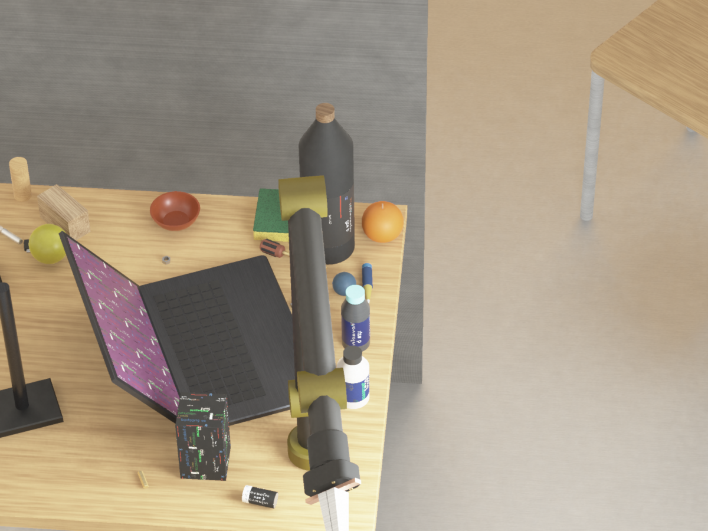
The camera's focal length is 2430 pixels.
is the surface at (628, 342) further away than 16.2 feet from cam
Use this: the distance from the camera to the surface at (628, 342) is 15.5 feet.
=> no
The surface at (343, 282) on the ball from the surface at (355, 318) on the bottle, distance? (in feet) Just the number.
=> 0.4
